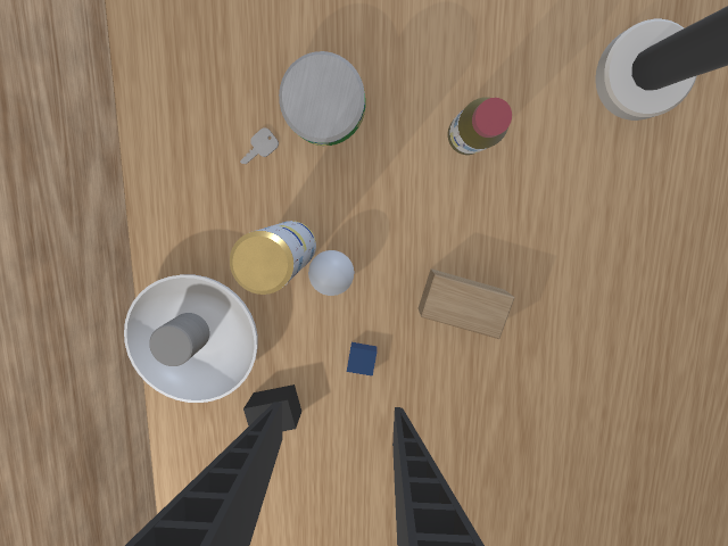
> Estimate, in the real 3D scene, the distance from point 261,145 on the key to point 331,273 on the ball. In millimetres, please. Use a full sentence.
The Euclidean distance from point 261,145 on the key to point 331,273 on the ball measures 160 mm.
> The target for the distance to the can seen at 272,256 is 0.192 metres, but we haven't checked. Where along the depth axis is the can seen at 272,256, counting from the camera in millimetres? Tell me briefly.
The can seen at 272,256 sits 334 mm from the camera.
